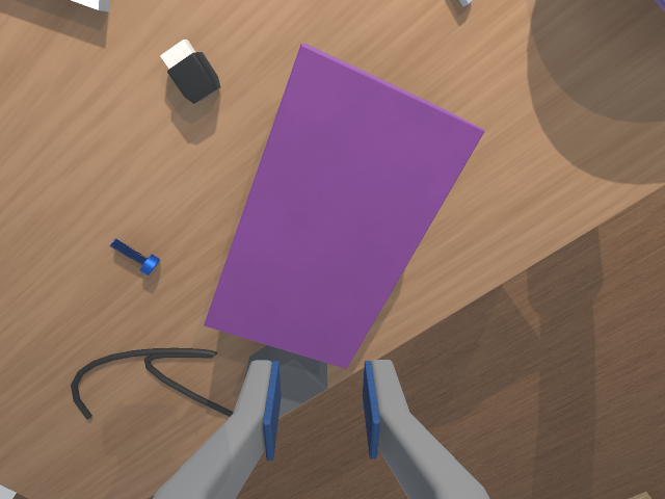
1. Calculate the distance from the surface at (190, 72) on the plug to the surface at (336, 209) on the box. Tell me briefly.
Looks like 0.12 m.
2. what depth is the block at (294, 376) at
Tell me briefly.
Close to 0.31 m.
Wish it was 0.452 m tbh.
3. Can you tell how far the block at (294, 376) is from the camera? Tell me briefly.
Depth: 0.31 m.
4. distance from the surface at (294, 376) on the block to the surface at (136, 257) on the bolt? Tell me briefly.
0.15 m or so.
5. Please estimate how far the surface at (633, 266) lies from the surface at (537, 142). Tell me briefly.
The distance is about 1.009 m.
